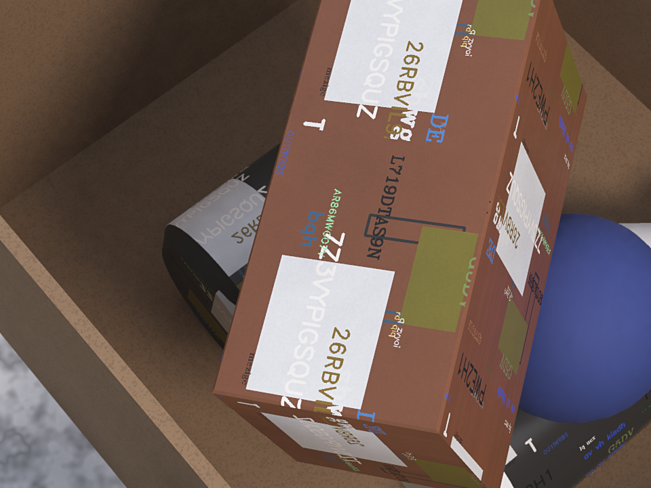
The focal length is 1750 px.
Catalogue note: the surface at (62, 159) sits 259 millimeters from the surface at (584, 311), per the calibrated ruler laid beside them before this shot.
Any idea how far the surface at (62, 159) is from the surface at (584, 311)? 259 millimeters
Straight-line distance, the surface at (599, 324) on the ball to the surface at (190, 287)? 173 millimeters
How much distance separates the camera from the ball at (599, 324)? 521 millimeters
